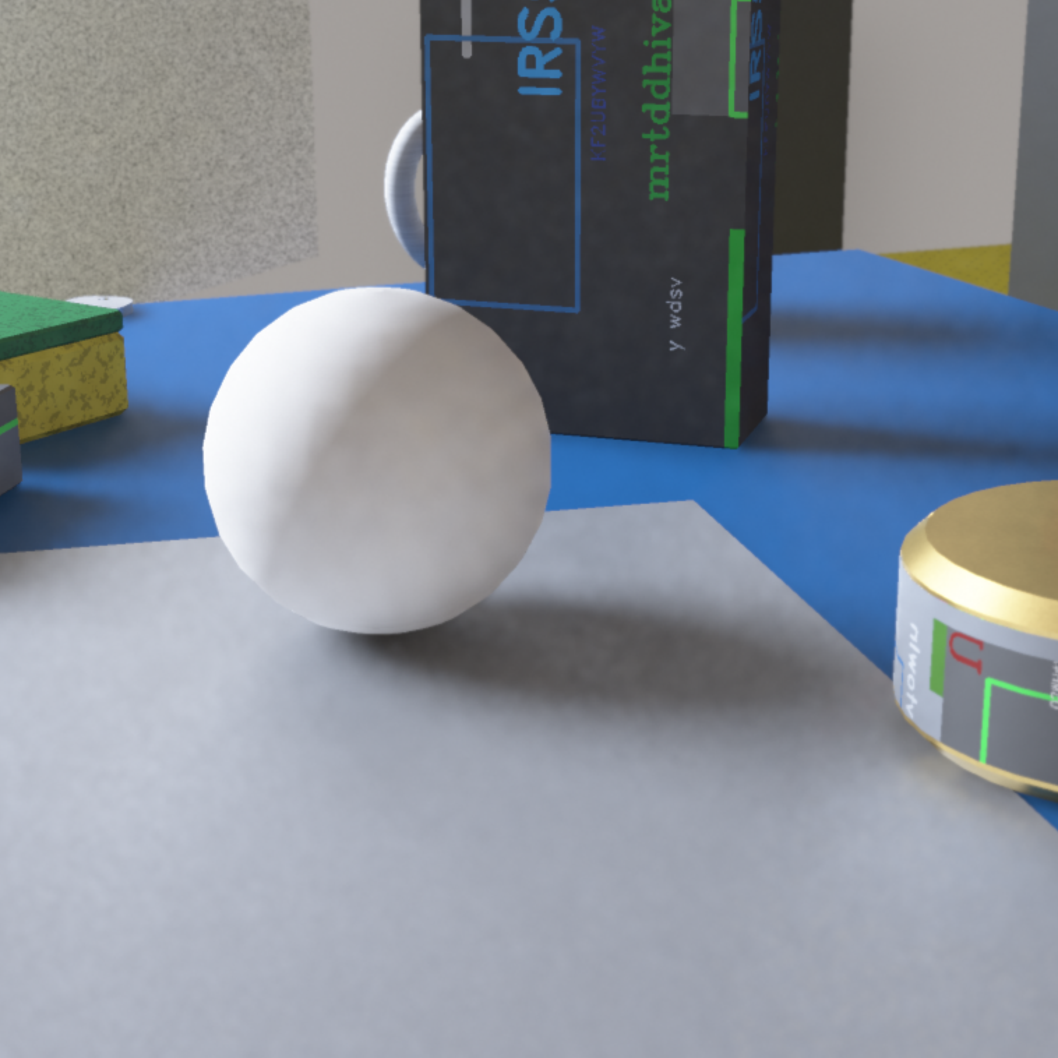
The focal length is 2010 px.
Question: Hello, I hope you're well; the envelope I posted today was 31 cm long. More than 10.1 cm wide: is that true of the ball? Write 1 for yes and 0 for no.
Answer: 0

